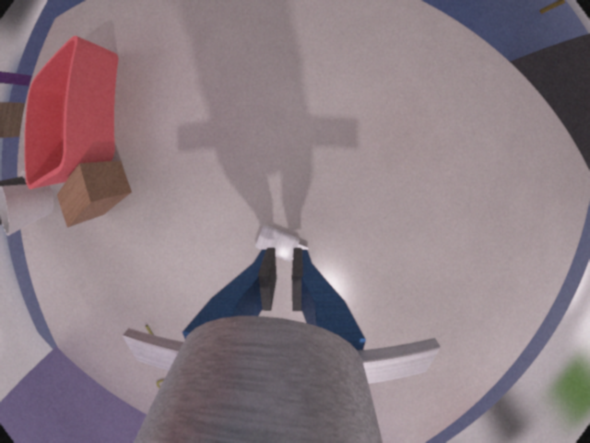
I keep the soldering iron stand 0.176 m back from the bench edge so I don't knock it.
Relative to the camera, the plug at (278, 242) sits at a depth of 0.173 m.
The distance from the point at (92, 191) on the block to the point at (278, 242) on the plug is 0.166 m.
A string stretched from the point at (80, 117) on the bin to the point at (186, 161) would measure 0.119 m.
